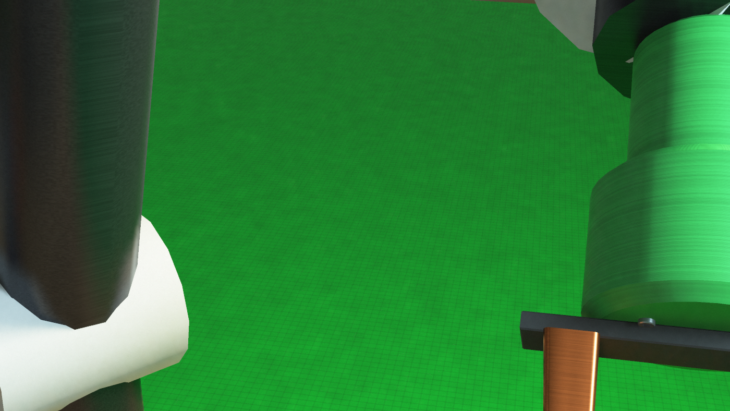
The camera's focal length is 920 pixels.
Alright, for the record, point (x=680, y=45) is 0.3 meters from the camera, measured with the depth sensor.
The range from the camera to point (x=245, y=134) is 3.034 meters.
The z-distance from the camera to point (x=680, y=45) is 0.3 meters.
